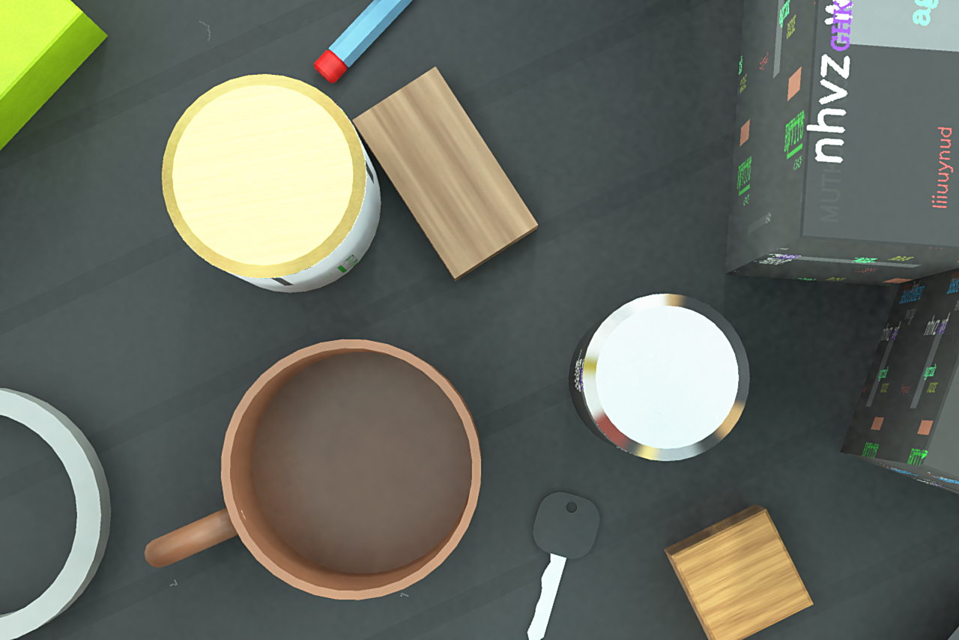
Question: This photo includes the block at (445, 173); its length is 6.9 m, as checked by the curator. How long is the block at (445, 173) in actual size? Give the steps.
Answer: 6.9 m can't be right, so I'll go by the picture.
Depth: about 89.7 cm
Edges: (393, 94), (497, 253)
Size in pixels = sqrt((497 - 393)^2 + (253 - 94)^2) = 190 px
Focal length: about 2480 px
Actual size = depth * size in pixels / focal length = 89.7 * 190 / 2480 = 6.9 cm
